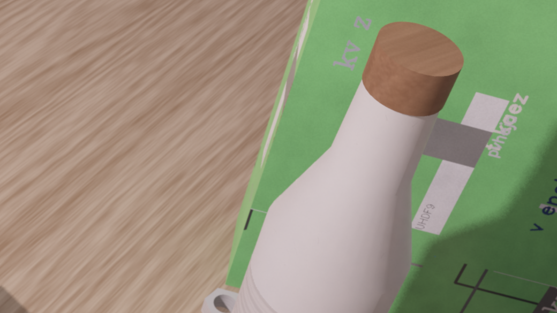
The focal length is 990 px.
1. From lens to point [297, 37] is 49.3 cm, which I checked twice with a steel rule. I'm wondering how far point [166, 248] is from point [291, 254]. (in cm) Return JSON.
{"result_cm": 19.5}
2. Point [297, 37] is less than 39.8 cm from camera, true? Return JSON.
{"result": false}
